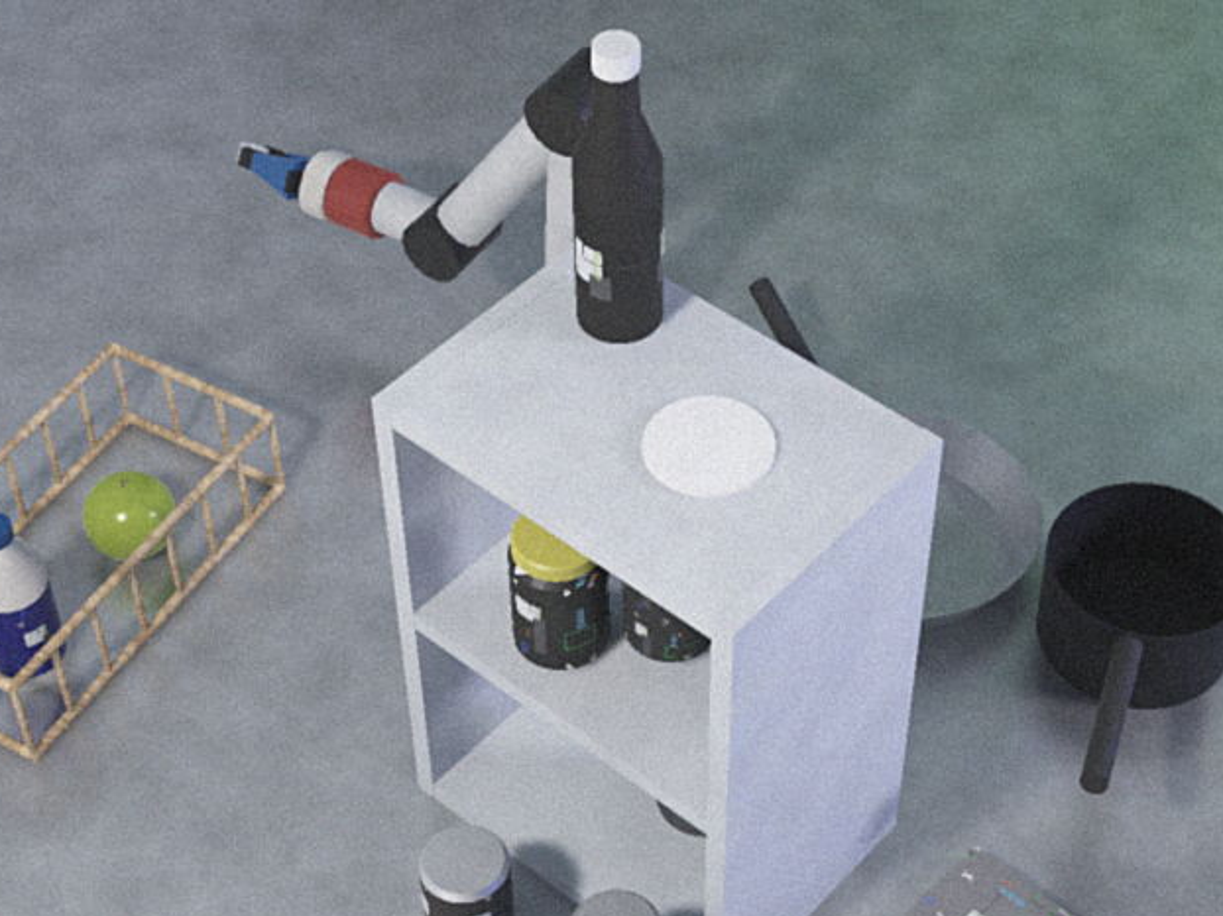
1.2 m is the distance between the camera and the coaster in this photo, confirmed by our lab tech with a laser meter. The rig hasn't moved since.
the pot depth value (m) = 1.57
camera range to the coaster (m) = 1.2
